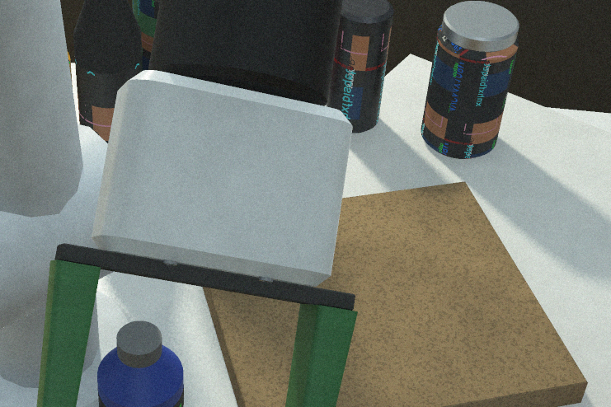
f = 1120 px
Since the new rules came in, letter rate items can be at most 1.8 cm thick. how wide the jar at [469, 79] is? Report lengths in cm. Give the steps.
Distance from the camera ≈ 103.3 cm
Edge pixels: (431, 72), (508, 87)
Span in pixels = √((508 − 431)² + (87 − 72)²) = 78 px
Real span = distance from the camera × span in pixels / focal length = 103.3 × 78 / 1120 = 7.2 cm
